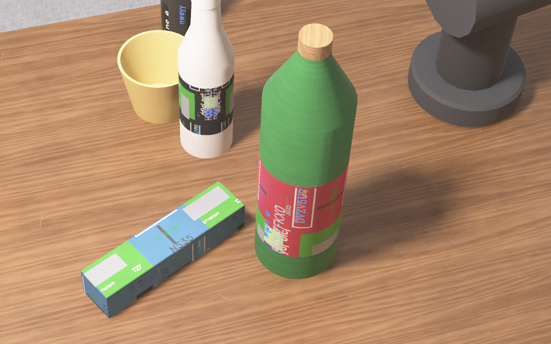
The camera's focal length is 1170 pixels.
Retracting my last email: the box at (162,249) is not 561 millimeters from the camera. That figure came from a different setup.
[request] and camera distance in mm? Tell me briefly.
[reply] That's 1193 millimeters.
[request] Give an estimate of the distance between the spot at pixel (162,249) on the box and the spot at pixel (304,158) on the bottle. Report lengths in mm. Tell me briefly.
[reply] It comes to 208 millimeters.
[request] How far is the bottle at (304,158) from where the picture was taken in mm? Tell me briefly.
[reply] 1072 millimeters from the camera.
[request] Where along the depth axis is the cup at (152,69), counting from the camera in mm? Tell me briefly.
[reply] Roughly 1373 millimeters.
